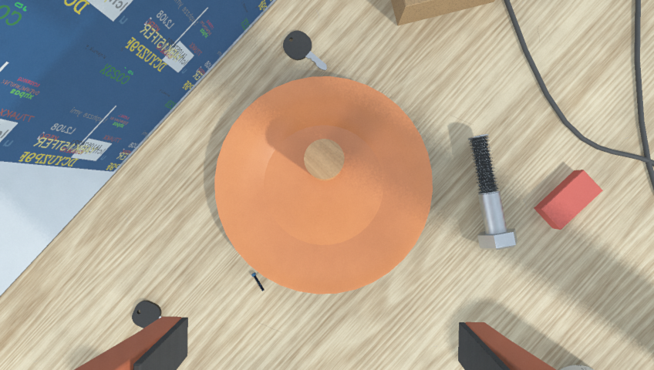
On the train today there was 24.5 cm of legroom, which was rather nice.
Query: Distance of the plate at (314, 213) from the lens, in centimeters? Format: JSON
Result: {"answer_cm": 38.8}
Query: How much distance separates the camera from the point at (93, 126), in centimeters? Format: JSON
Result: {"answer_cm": 95.4}
